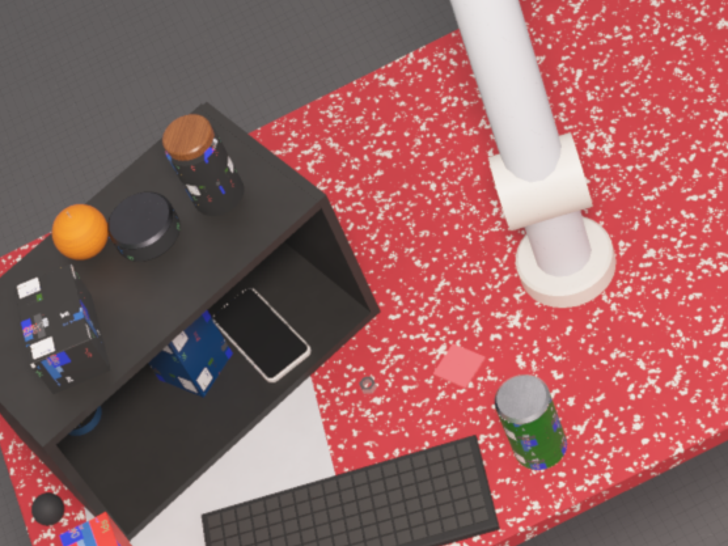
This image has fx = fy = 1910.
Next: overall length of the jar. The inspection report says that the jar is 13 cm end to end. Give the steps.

Actual size = 13.0 cm (as stated)
So the length is 13.0 cm.
